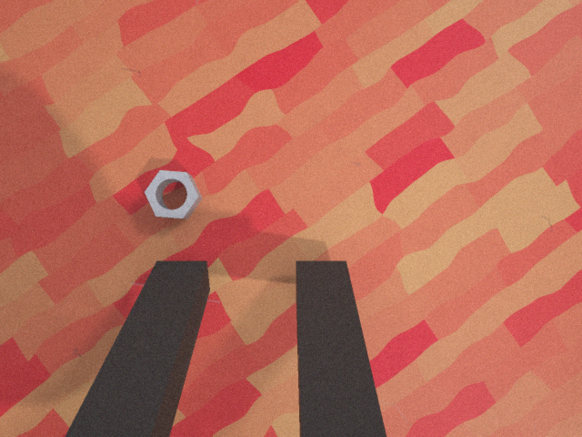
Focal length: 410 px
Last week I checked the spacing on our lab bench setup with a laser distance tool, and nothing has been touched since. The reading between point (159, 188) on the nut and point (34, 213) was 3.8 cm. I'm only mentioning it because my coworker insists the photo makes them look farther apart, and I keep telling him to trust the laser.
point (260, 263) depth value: 12 cm
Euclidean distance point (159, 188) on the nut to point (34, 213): 3.8 cm
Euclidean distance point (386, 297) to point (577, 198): 6.6 cm
